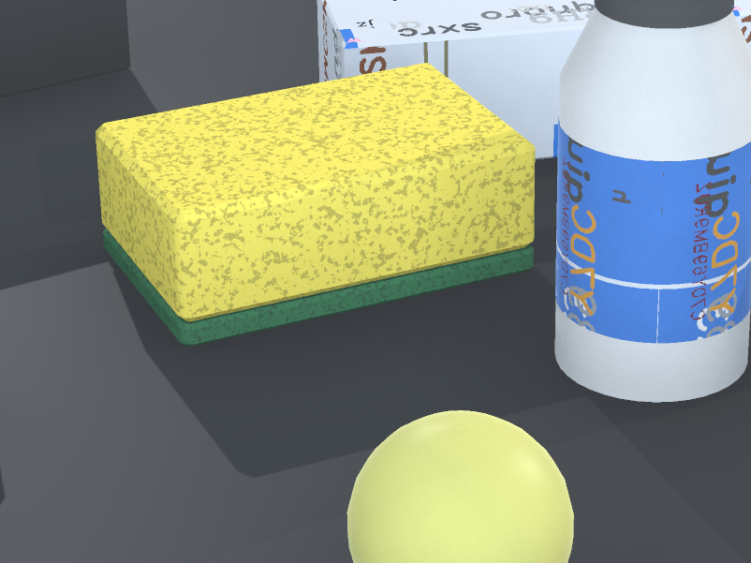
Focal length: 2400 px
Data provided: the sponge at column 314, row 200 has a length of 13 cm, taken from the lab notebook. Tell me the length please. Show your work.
Real size = 13.0 cm (your figure)
So the length is 13.0 cm.
